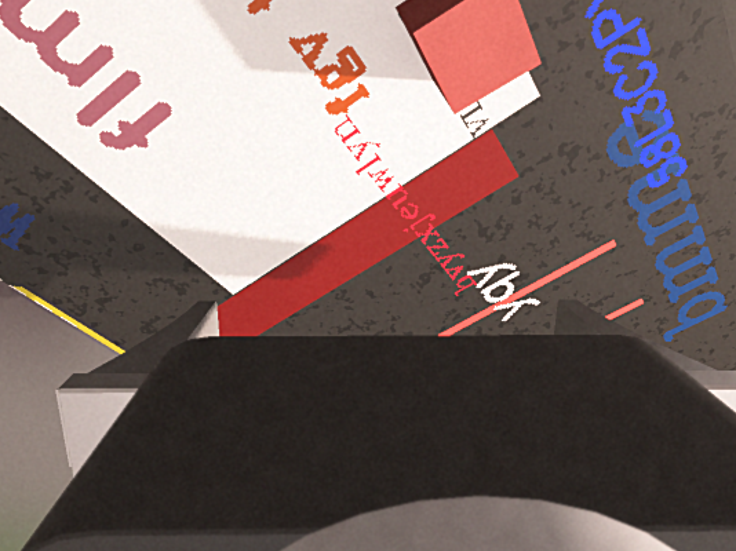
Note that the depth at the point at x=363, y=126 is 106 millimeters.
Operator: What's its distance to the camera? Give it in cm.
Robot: 10.6cm.
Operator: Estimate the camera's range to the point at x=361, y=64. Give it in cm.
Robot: It's 9.8cm away.
